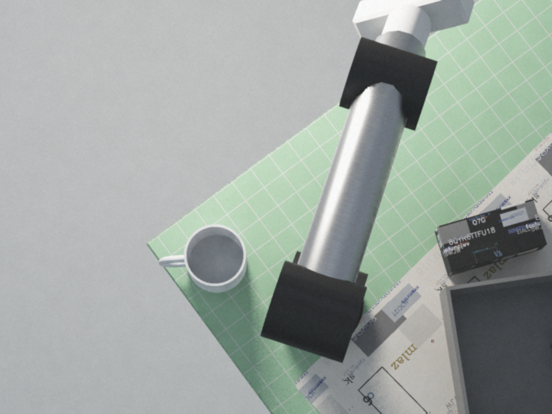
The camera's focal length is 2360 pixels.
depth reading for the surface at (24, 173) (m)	4.25
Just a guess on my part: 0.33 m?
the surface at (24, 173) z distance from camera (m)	4.25
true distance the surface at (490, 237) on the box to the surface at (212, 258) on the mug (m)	0.39
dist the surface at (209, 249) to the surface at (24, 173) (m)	1.03
